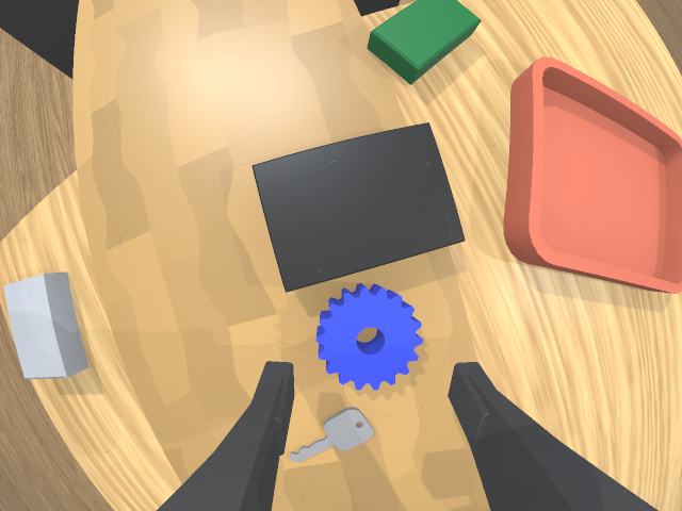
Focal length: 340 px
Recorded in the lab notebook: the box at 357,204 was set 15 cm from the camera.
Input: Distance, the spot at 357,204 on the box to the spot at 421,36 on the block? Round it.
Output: about 10 cm
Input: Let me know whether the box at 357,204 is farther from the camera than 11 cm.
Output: yes
